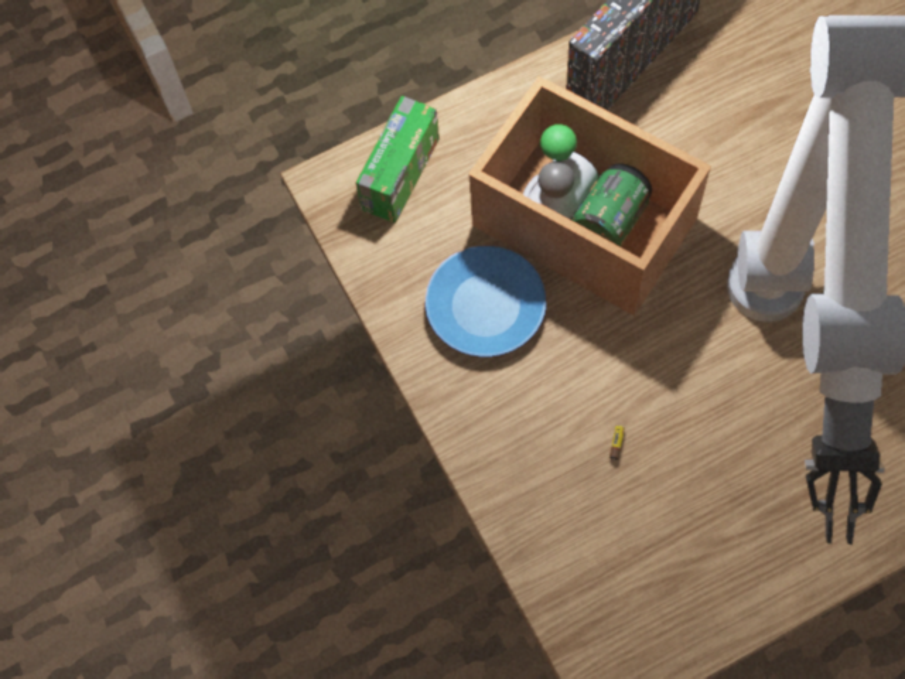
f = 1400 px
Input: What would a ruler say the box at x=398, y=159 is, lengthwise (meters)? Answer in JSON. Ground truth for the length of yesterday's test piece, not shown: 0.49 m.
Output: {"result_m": 0.19}
